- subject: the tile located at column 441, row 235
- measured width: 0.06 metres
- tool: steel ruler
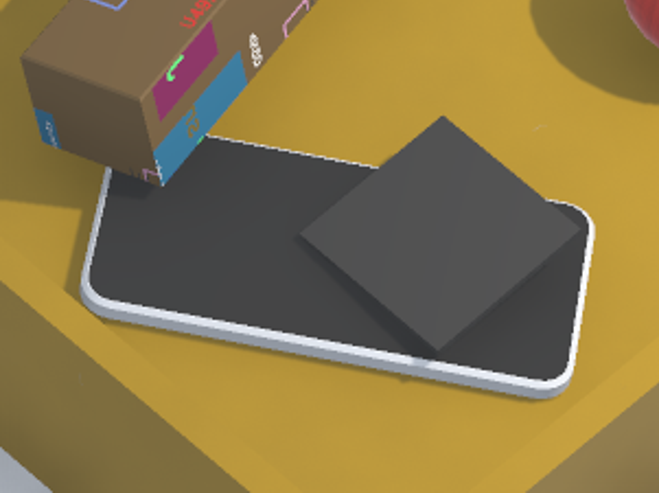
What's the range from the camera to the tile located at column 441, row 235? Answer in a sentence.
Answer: It's 1.86 metres away.
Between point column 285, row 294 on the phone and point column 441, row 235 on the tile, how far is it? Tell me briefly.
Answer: Straight line: 0.05 metres.
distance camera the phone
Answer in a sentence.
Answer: The camera is 1.85 metres from the phone.
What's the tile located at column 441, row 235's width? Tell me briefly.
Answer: Using the given value, 0.06 metres.
